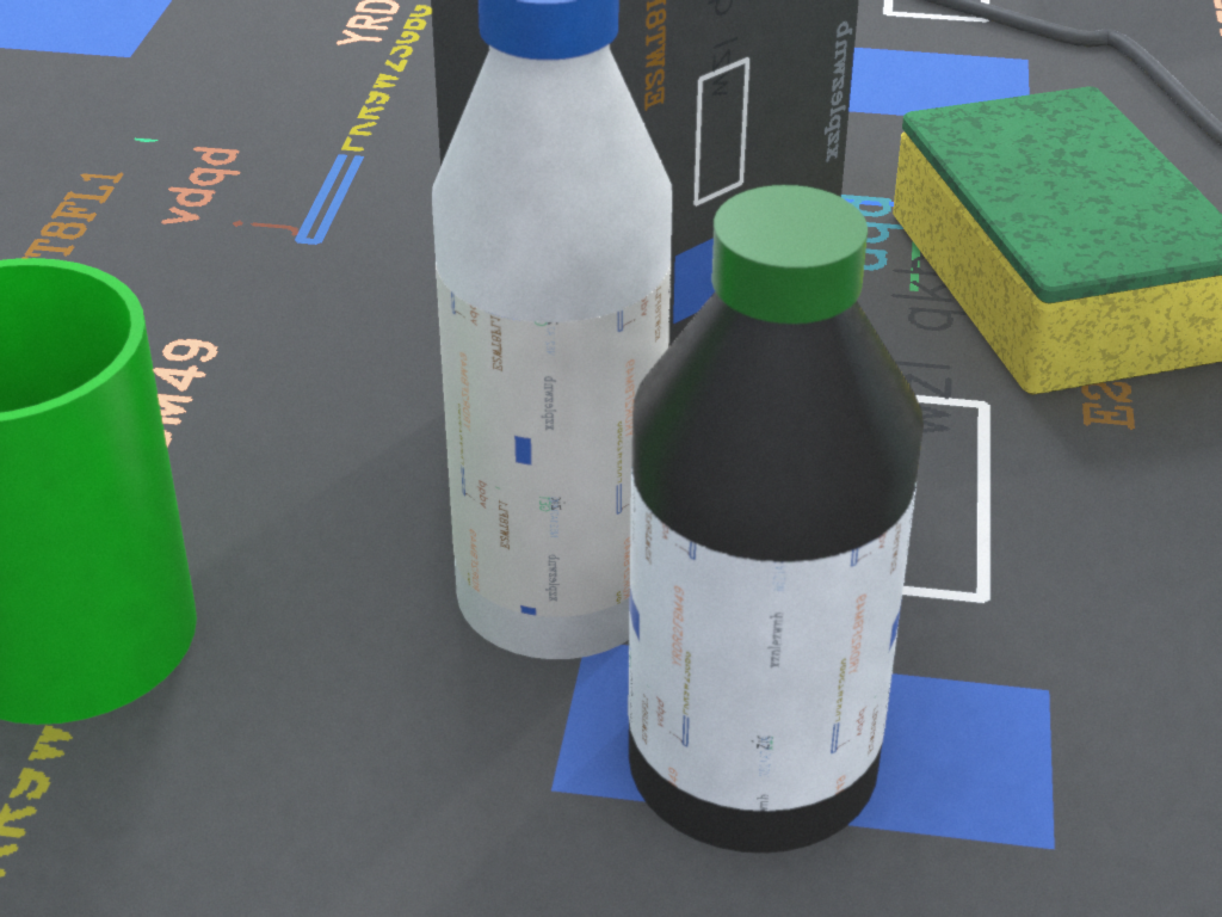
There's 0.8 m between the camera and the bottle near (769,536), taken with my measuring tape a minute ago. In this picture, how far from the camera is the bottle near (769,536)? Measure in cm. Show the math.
Depth = 80.0 cm (your figure)
So the depth is 80.0 cm.
